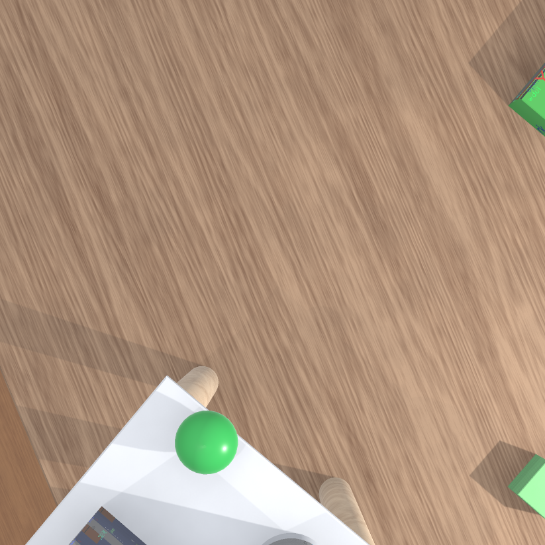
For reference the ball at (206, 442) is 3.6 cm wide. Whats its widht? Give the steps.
Actual span = 3.6 cm (your figure)
Answer: 3.6 cm
